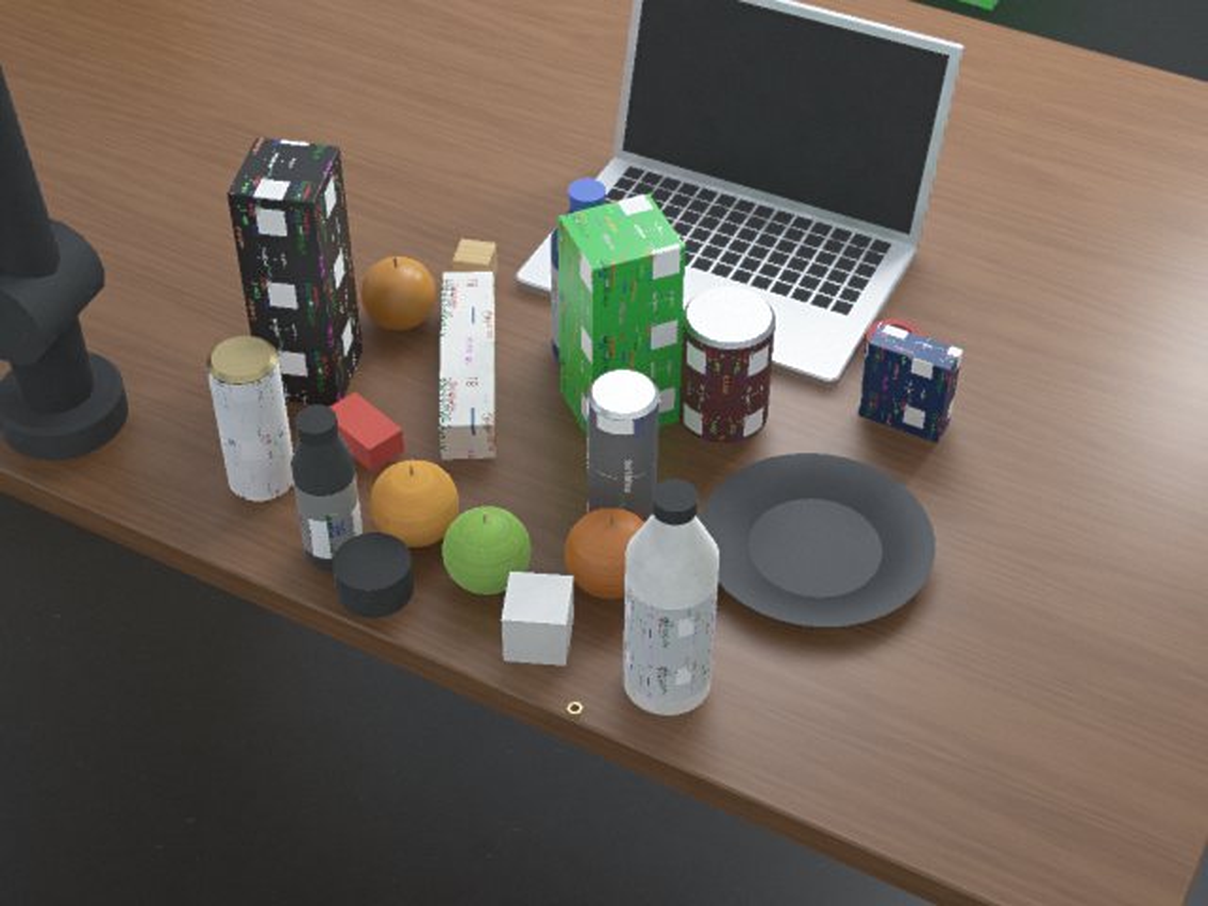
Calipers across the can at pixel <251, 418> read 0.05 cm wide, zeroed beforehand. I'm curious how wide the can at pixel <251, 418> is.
It looks closer to 0.05 meters, so I'd double-check that 0.05 cm.
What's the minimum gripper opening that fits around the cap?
0.06 meters.
